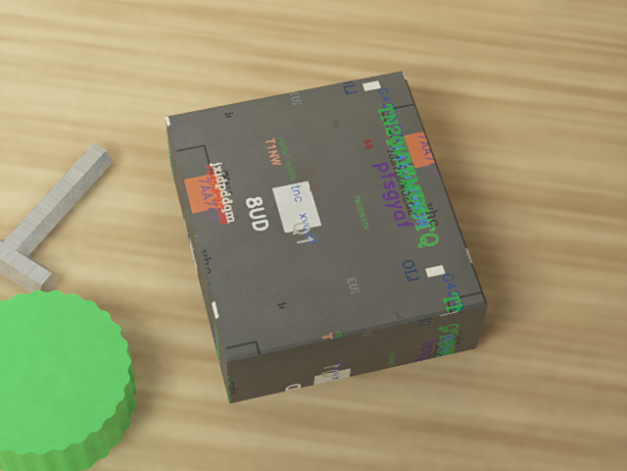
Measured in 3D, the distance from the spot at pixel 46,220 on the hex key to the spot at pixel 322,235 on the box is 8.8 centimetres.
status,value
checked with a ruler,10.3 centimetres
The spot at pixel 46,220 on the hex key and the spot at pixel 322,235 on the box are 10.3 centimetres apart.
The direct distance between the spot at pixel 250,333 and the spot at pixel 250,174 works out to 6.1 centimetres.
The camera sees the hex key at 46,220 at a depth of 52.2 centimetres.
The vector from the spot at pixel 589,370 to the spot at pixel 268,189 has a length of 12.7 centimetres.
